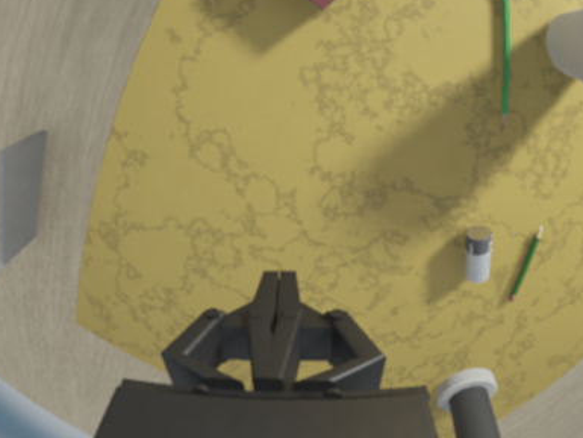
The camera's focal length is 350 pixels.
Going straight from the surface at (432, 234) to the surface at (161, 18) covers 30.7 cm.
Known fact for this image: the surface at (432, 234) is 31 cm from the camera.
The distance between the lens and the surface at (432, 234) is 31 cm.
